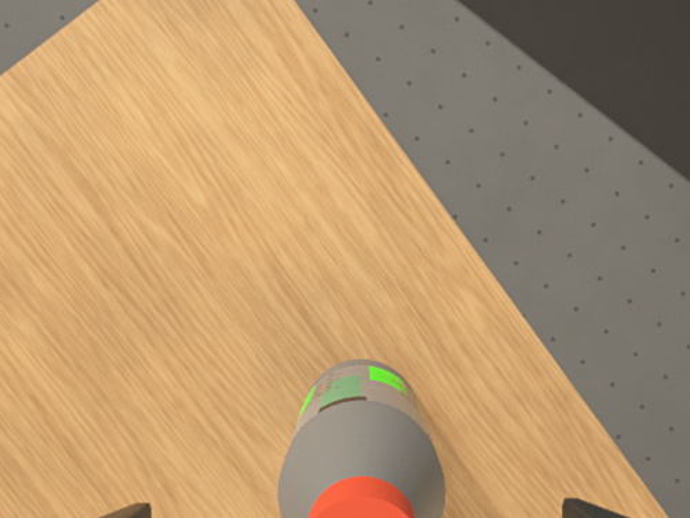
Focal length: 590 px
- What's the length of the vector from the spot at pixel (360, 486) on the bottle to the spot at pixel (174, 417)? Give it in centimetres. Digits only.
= 14.2
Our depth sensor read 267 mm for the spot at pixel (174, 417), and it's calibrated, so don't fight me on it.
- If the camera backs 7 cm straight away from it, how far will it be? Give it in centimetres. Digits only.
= 33.7
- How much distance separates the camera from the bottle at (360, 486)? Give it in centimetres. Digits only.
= 15.1
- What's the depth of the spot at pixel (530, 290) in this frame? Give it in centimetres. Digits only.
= 26.2
